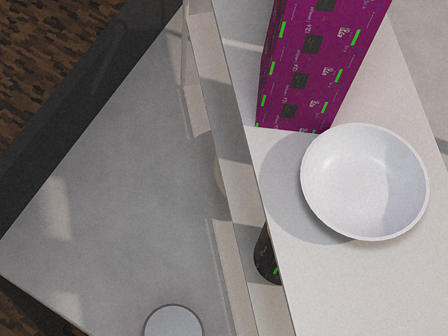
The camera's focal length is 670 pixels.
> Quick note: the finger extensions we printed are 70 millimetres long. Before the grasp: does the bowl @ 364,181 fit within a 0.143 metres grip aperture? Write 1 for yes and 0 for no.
1
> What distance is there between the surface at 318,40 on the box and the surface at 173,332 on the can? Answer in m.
0.523
